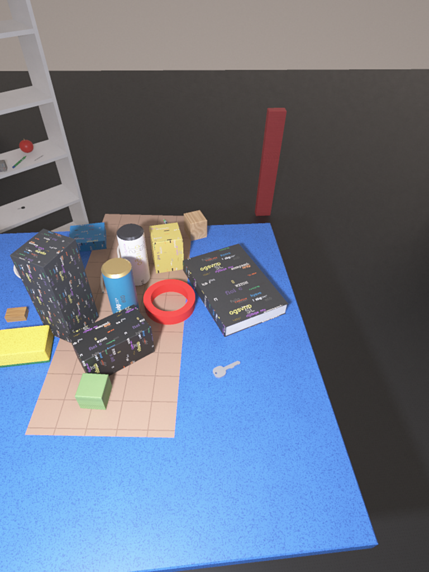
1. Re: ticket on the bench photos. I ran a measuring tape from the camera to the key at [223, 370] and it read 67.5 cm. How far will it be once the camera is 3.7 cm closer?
63.8 cm
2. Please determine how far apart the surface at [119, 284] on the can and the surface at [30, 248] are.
15.2 cm
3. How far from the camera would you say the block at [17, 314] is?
73.9 cm
